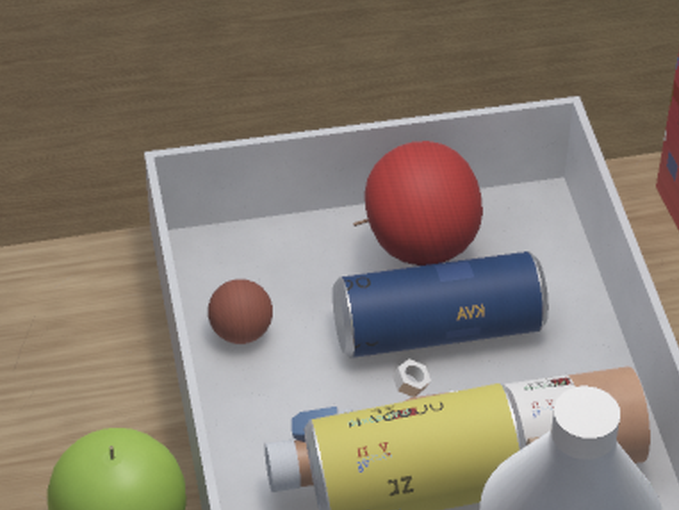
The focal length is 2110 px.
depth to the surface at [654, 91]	2.58 m
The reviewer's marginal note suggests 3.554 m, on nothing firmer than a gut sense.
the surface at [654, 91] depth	2.58 m
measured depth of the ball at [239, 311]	1.358 m
